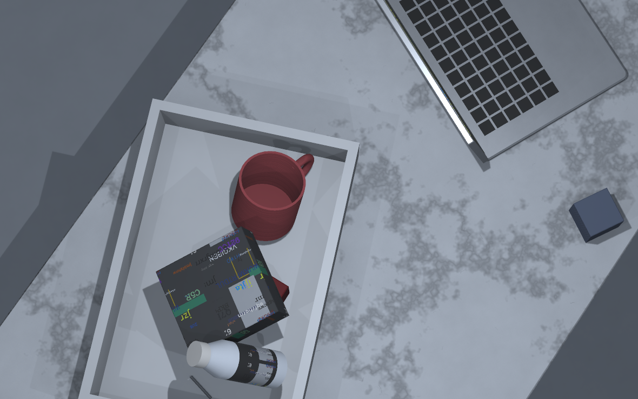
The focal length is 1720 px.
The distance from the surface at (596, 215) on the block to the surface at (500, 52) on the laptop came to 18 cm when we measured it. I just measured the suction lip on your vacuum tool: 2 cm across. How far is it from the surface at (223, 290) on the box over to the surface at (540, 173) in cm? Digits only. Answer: 32
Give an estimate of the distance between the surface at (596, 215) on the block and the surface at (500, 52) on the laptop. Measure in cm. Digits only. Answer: 18
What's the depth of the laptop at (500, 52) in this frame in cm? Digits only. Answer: 160
